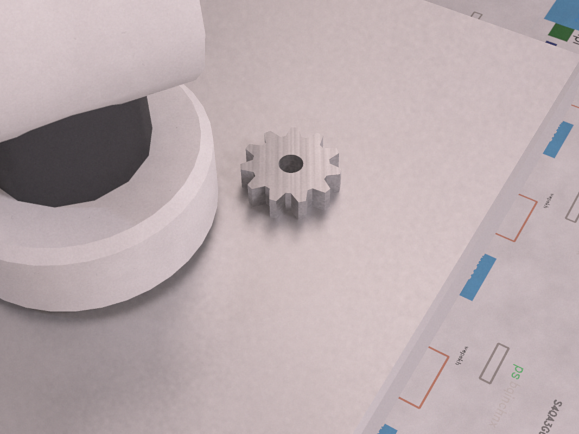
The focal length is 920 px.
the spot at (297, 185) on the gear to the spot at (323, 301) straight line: 1.8 in.
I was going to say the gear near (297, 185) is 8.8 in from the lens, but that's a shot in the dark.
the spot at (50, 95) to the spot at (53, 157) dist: 1.4 in.
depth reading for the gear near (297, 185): 13.4 in.
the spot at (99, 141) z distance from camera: 11.4 in.
